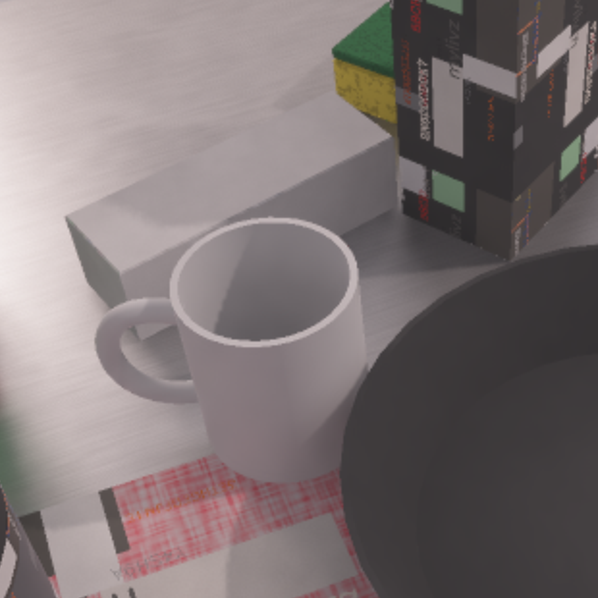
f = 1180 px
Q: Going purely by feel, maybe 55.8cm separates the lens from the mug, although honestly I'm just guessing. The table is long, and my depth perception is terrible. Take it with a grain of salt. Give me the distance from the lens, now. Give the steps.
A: Physical span ~ 8.6 cm
Endpoints: (174, 270), (352, 403)
Span in the image = sqrt((352 - 174)**2 + (403 - 270)**2) = 222 px
Distance from the camera = focal length * physical span / span in the image = 1180 * 8.6 / 222 = 45.7 cm
